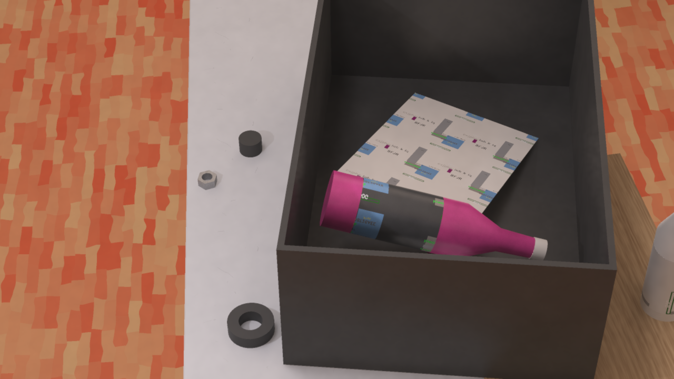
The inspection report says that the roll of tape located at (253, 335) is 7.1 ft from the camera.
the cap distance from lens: 8.2 ft.
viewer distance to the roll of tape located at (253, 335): 7.1 ft.
